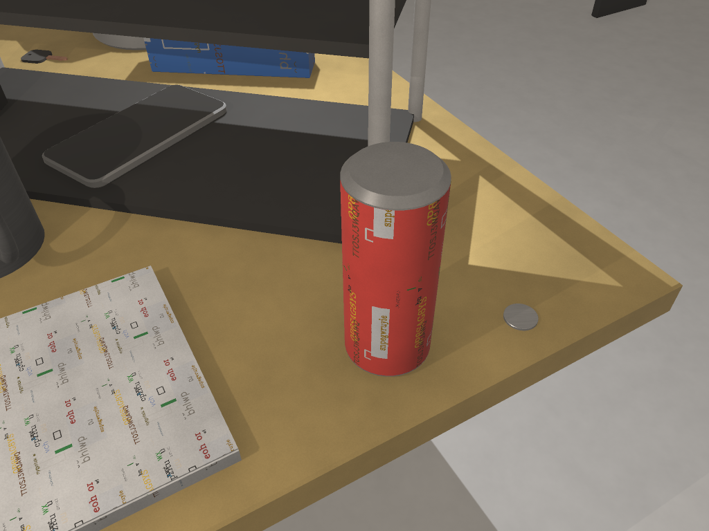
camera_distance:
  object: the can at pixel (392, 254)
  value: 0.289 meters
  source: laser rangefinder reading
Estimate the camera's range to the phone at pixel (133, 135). The scene depth at the phone at pixel (133, 135) is 0.529 meters.
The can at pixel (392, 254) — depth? Relative to the camera, the can at pixel (392, 254) sits at a depth of 0.289 meters.
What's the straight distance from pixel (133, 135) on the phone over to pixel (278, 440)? Going straight from pixel (133, 135) on the phone to pixel (278, 440) covers 0.325 meters.
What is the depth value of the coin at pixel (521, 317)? The camera is separated from the coin at pixel (521, 317) by 0.393 meters.
